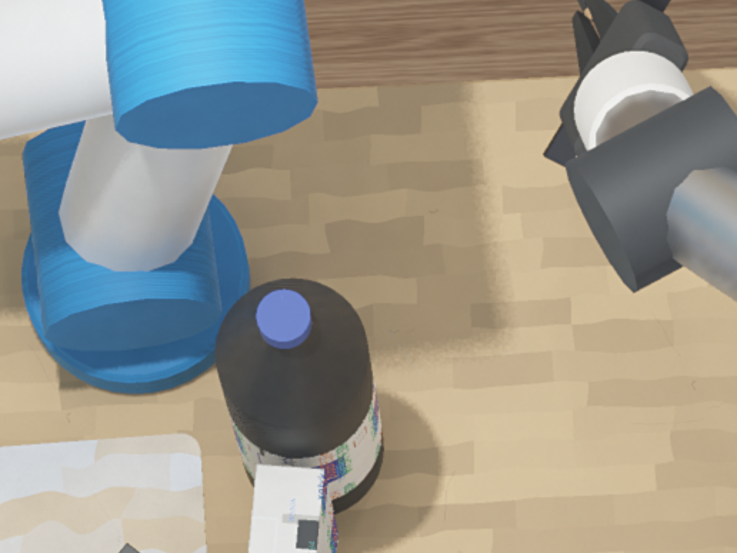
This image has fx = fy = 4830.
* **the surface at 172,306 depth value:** 2.87 m
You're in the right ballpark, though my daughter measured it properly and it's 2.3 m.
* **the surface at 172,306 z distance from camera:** 2.3 m
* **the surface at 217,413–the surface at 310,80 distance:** 0.41 m
